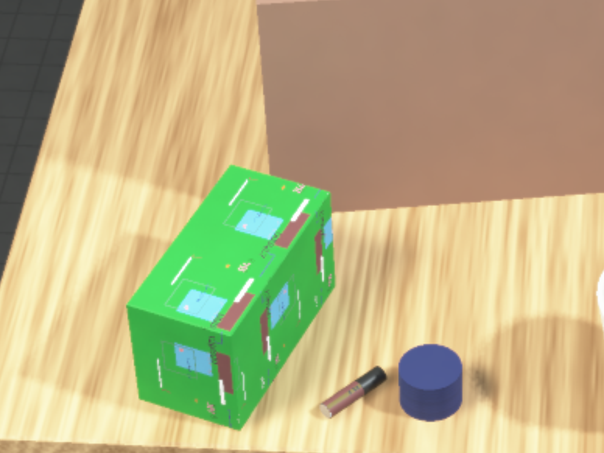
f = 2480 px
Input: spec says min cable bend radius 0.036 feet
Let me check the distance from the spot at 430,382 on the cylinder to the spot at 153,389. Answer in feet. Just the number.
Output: 0.5
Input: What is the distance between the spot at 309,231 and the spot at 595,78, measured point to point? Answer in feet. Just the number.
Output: 0.7
